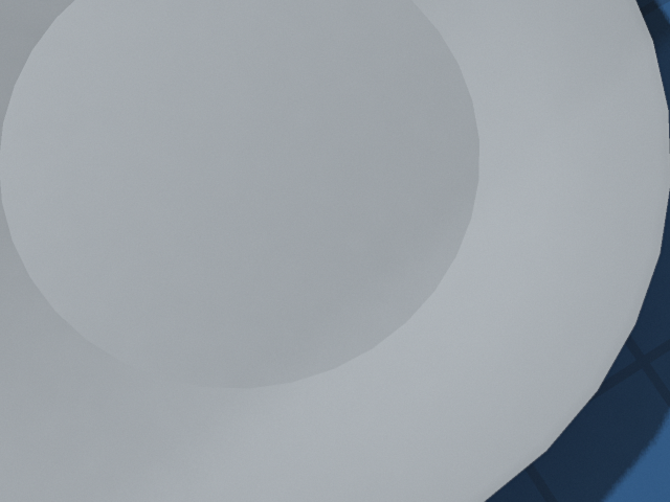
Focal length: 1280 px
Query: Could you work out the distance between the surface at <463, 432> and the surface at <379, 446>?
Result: Taking depth into account, the surface at <463, 432> and the surface at <379, 446> are 2.2cm apart.
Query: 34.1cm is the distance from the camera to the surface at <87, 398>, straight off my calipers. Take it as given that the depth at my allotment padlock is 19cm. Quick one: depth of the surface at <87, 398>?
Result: The distance from the camera to the surface at <87, 398> is 34.1cm.
